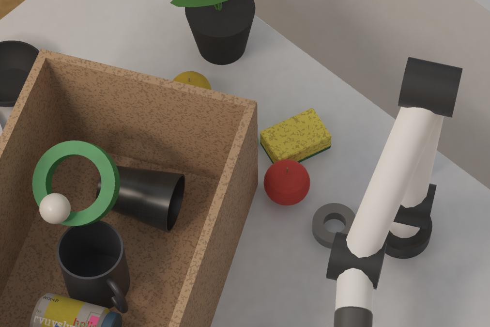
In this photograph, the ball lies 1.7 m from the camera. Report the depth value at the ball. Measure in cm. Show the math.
Depth ≈ 170.0 cm, as given
No estimate is needed, so the answer is 170.0 cm.
